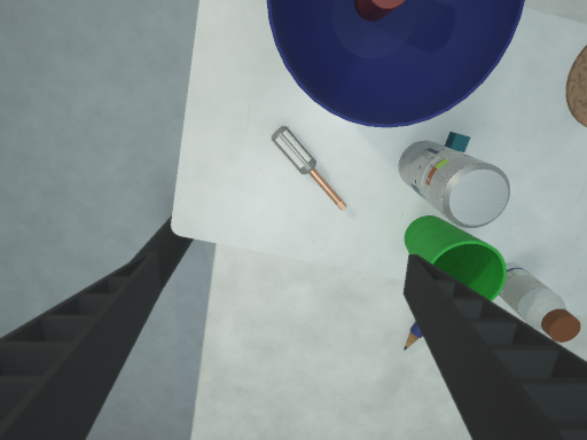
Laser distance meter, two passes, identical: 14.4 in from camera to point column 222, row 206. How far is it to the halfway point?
7.2 in.

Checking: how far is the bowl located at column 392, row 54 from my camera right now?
12.6 in.

